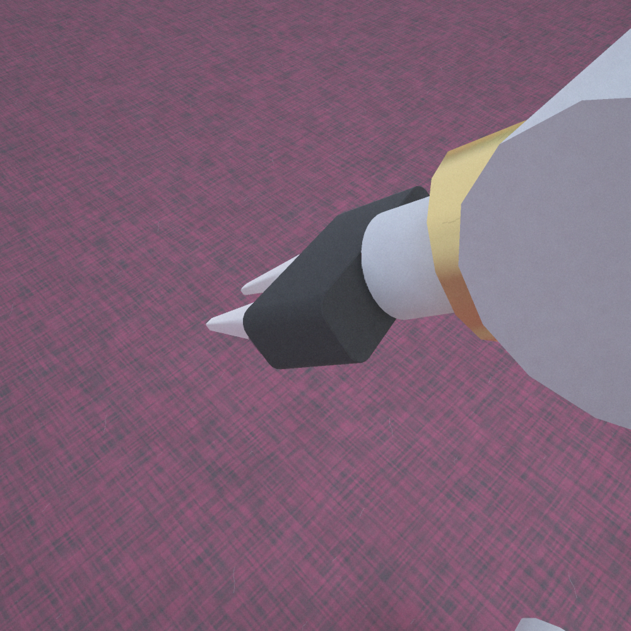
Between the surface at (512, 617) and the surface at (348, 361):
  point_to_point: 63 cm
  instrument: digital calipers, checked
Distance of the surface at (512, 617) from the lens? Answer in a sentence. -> The depth is 73 cm.
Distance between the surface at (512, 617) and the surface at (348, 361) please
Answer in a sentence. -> I get 63 cm.
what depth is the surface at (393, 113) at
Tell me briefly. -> 146 cm from the camera.
